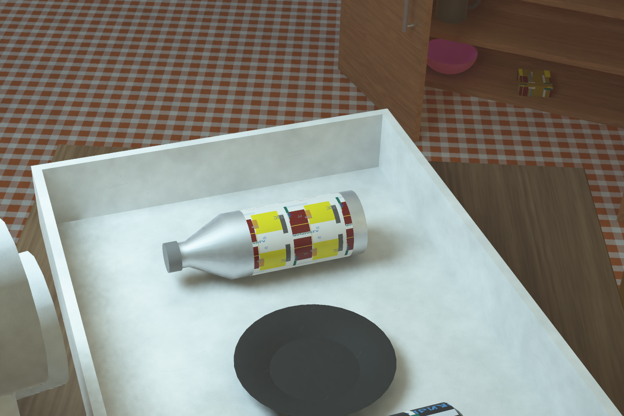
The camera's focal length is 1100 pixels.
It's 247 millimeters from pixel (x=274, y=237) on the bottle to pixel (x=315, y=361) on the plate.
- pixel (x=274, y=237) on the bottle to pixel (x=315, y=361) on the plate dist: 247 millimeters.
